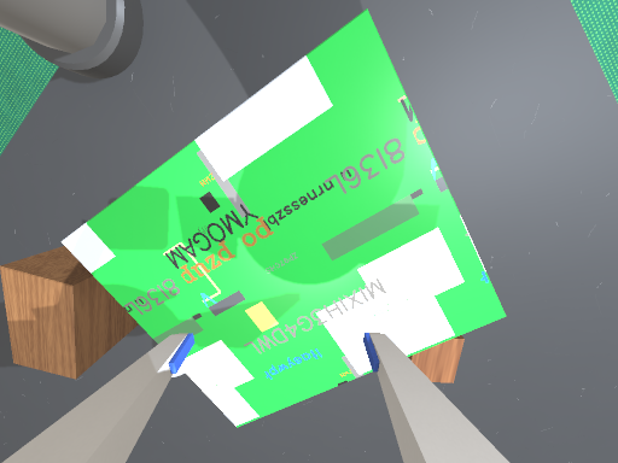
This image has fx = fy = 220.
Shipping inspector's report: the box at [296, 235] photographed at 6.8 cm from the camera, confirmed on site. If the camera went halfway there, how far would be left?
3.4 cm.
